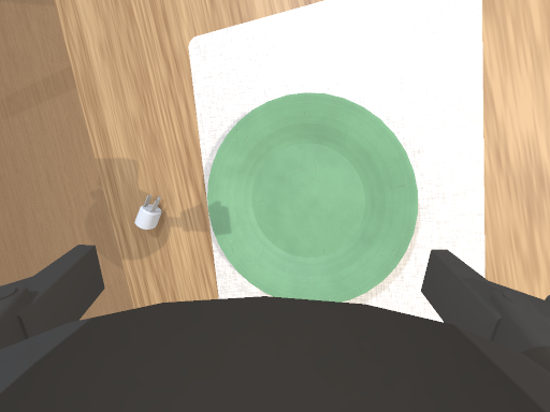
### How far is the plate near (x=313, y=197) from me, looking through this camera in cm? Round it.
33 cm

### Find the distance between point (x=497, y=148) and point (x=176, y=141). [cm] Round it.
35 cm

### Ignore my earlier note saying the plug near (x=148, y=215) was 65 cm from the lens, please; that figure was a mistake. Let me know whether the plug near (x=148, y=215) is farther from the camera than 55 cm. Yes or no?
no

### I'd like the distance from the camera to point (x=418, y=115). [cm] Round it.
29 cm

